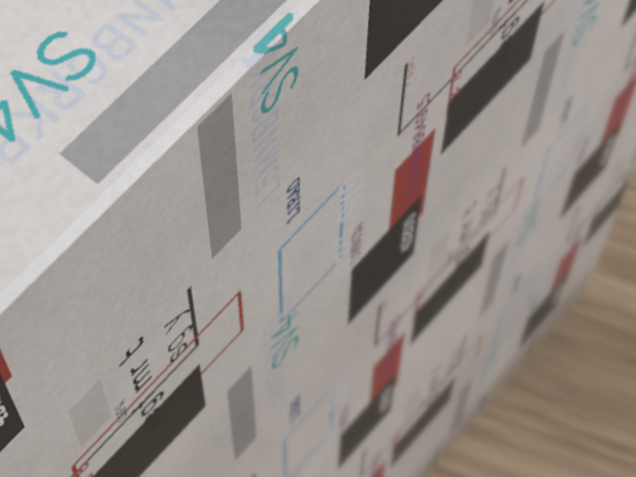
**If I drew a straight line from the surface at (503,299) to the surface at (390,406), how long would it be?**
34mm

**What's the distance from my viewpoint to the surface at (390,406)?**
261mm

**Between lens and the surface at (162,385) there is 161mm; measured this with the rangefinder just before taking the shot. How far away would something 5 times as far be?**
805mm

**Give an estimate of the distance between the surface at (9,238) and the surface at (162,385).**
42mm

